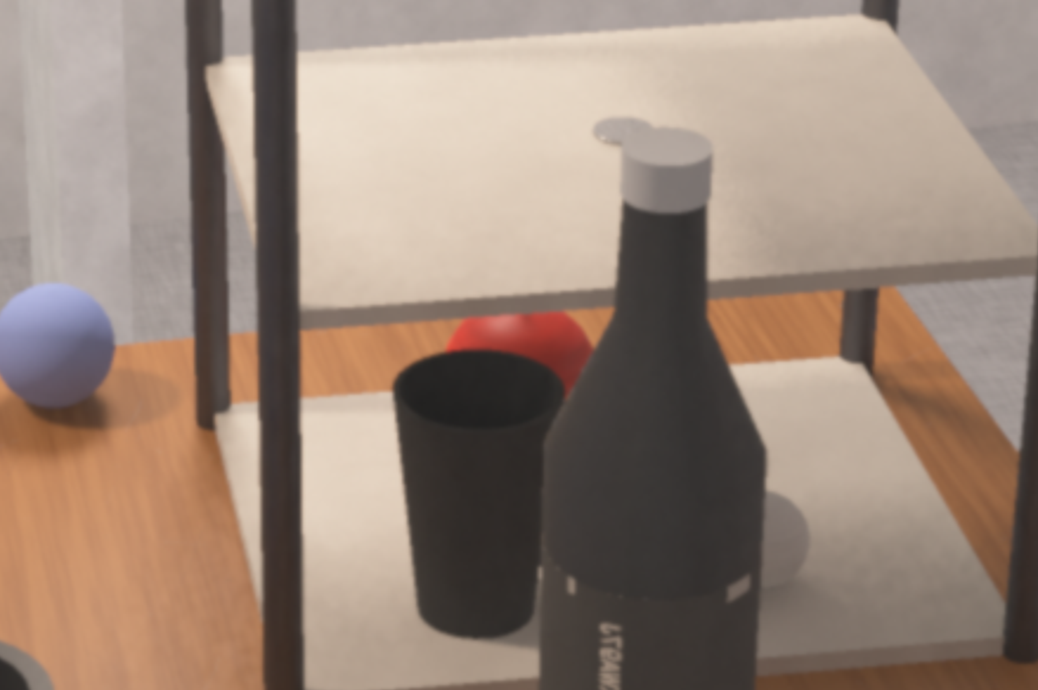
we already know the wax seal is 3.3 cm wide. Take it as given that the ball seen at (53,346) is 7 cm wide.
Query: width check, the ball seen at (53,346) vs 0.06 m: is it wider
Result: Yep
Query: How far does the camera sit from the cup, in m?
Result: 1.75 m
